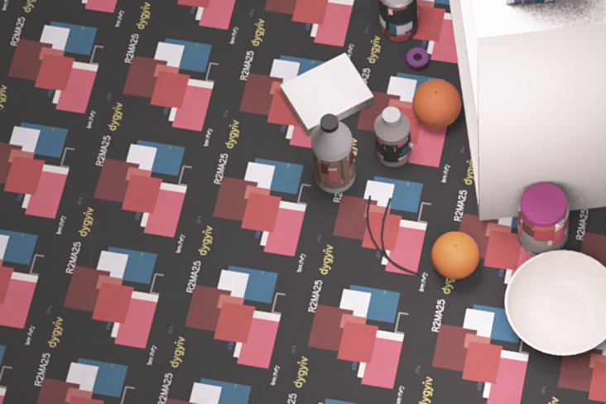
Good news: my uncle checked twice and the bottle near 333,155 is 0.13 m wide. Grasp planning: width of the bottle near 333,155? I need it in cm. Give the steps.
Physical size = 13.0 cm (from the question)
There's nothing to calculate: the width is 13.0 cm.
